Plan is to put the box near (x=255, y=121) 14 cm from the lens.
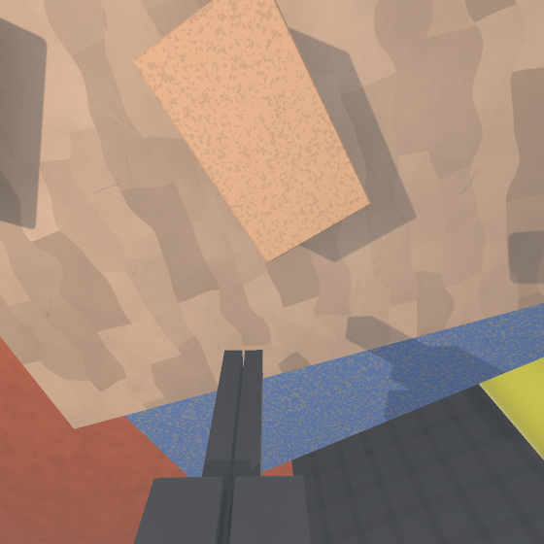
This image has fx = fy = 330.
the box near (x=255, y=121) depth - 13.3 cm
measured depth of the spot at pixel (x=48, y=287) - 22.2 cm
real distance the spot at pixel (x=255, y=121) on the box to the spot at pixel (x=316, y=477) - 58.4 cm
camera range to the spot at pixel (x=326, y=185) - 14.5 cm
